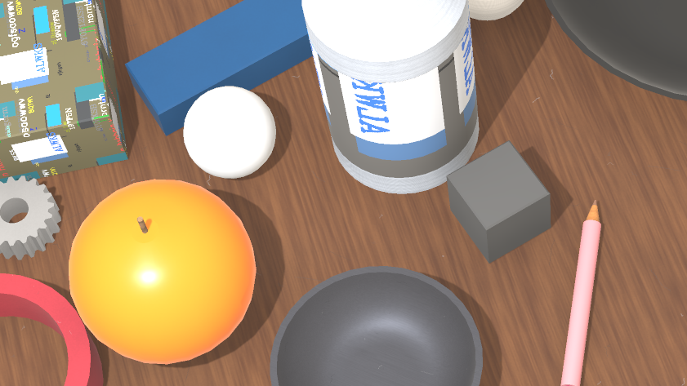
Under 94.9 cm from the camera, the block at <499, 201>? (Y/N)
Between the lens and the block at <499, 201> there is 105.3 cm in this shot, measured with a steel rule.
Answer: N
